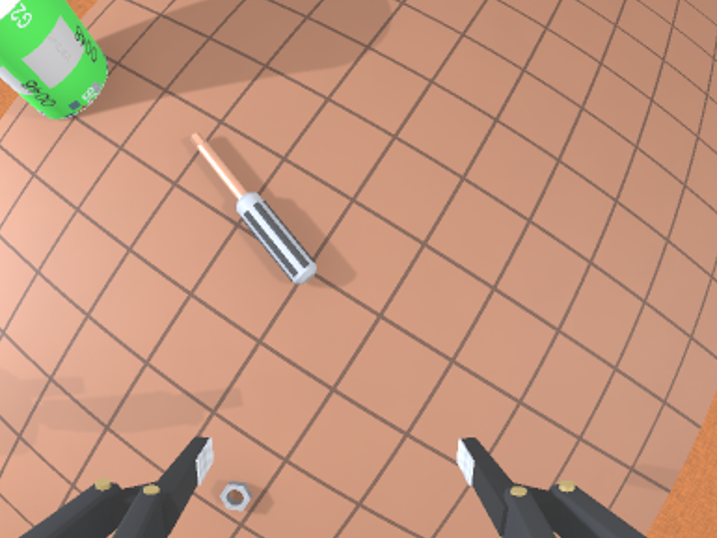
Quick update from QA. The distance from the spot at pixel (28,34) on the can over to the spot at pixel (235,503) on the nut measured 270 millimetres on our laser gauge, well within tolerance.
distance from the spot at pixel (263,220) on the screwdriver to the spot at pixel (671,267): 256 millimetres
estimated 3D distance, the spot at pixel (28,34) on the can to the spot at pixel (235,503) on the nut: 270 millimetres
